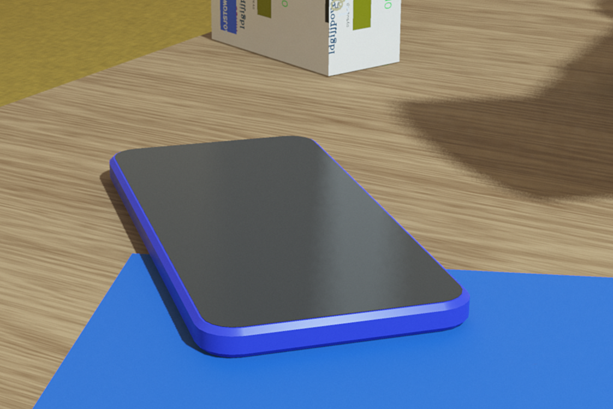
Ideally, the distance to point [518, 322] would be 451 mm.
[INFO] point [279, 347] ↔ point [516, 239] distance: 110 mm.
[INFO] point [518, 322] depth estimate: 368 mm.
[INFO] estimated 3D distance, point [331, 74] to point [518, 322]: 261 mm.
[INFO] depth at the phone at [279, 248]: 395 mm.
